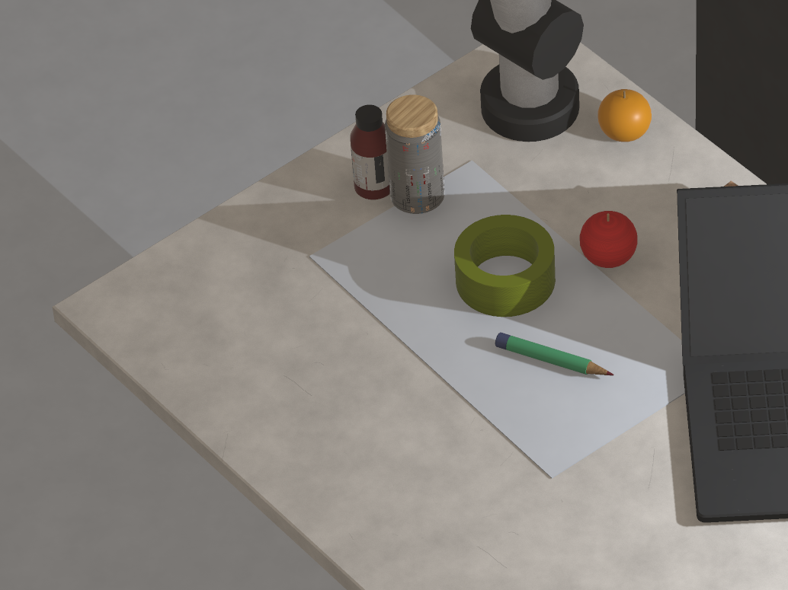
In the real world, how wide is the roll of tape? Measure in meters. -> The physical width of the roll of tape comes out to 0.11 meters.
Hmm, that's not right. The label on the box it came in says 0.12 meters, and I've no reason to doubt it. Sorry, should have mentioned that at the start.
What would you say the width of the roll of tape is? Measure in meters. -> Measured across, the roll of tape comes to 0.12 meters.
